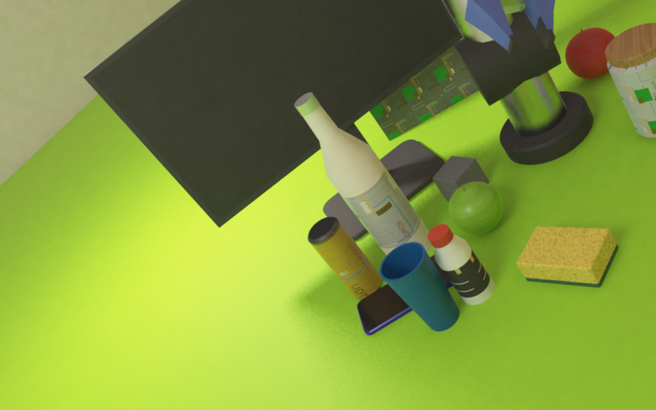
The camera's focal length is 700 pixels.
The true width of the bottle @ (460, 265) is 4.5 cm.
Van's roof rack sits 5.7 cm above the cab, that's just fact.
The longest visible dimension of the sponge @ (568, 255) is 10.7 cm.
